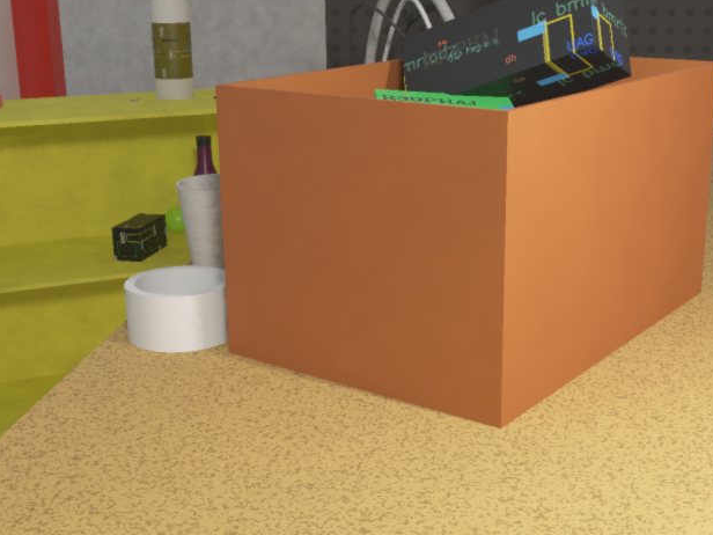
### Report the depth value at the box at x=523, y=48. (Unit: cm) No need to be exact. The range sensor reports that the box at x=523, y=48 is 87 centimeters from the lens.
87 centimeters

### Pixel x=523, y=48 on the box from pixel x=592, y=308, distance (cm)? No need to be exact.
22 centimeters

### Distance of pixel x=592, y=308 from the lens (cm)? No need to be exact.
80 centimeters

